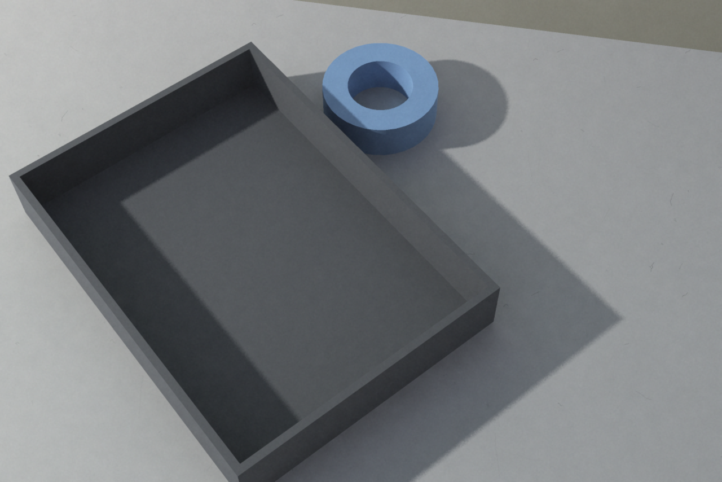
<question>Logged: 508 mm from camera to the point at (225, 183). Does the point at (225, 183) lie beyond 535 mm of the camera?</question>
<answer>Nope</answer>
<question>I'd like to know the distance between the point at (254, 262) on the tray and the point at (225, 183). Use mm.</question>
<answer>It comes to 47 mm.</answer>
